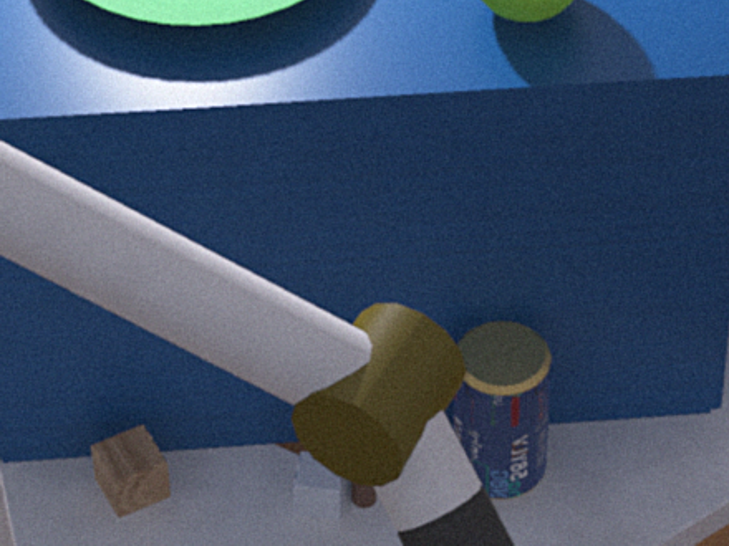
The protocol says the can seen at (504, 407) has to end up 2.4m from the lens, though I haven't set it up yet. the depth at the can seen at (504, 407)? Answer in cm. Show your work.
Real size ≈ 6.4 cm
Edges: (454, 410), (547, 410)
Size in the image = 547 − 454 = 93 px
Focal length ≈ 3260 px
Distance from the camera = focal length × real size ÷ size in the image = 3260 × 6.4 ÷ 93 = 224.3 cm
